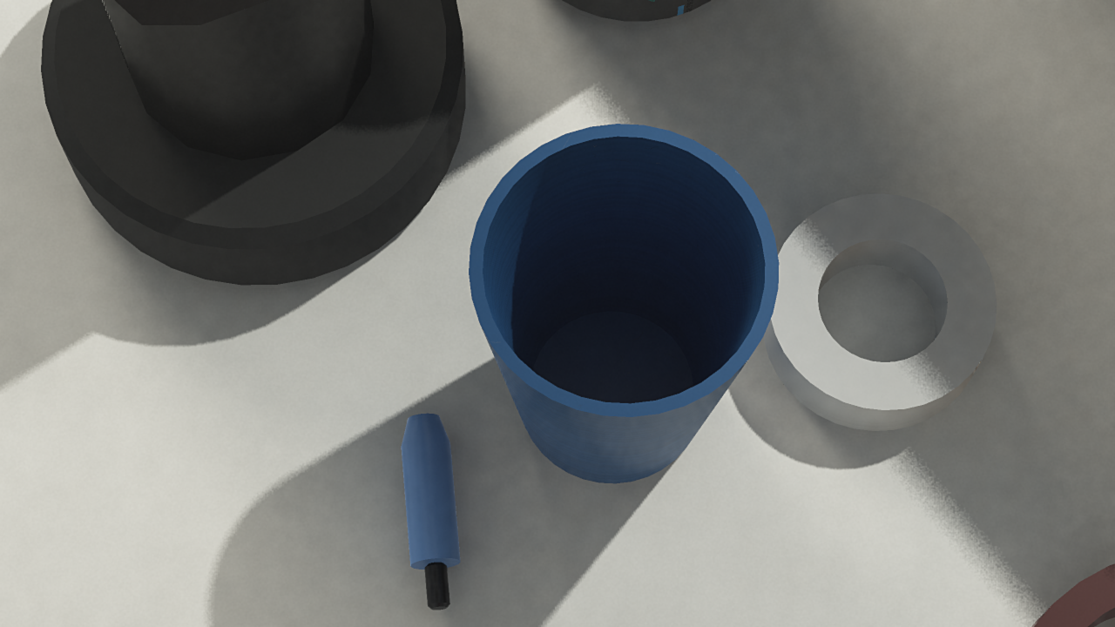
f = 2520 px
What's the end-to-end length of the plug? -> Somewhere around 1.9 inches.
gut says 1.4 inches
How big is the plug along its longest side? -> around 1.9 inches
